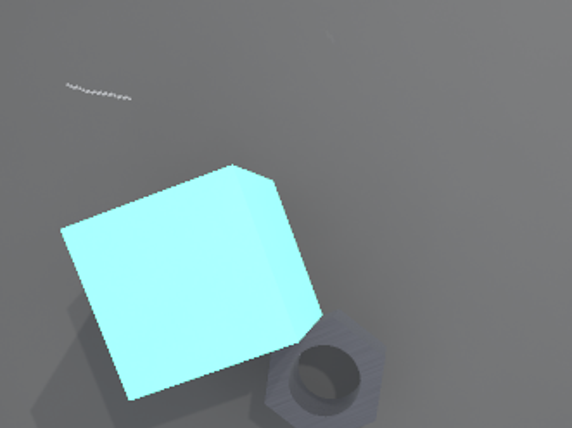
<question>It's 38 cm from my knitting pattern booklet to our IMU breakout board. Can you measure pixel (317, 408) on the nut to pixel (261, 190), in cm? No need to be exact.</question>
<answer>That's roughly 5 cm.</answer>
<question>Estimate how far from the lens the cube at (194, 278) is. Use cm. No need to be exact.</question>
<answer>Its depth is about 11 cm.</answer>
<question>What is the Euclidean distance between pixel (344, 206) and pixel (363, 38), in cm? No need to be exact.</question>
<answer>Estimated: 4 cm.</answer>
